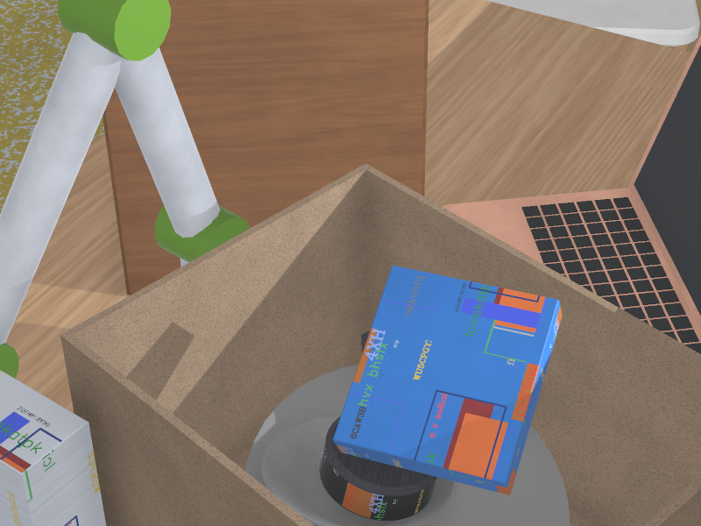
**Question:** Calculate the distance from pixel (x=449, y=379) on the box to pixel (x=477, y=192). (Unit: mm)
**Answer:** 553

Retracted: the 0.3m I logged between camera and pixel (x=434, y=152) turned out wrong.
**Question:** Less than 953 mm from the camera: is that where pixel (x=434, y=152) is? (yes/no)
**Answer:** No

